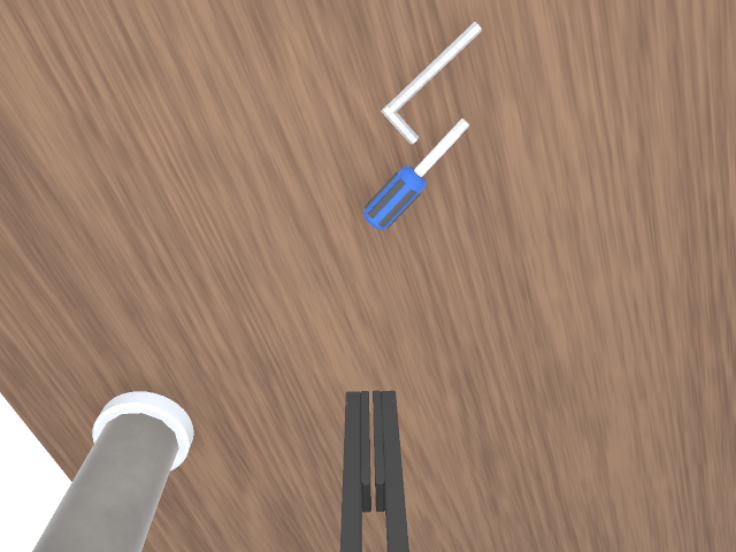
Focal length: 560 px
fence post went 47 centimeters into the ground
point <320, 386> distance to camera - 53 centimeters
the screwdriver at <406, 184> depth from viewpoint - 42 centimeters
